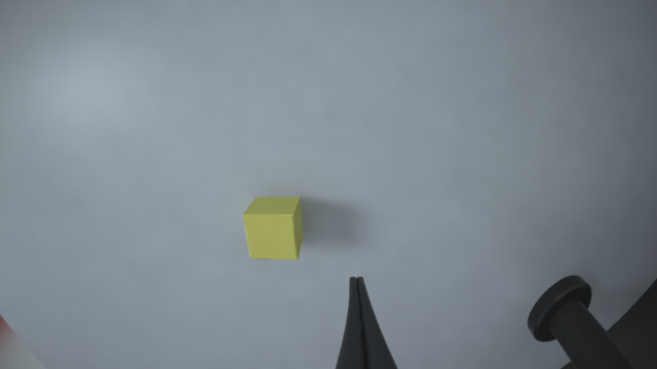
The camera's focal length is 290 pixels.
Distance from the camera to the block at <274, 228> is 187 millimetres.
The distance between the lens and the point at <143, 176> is 217 millimetres.
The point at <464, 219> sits 218 millimetres from the camera.
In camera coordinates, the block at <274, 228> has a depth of 187 millimetres.
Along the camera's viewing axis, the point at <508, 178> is 205 millimetres out.
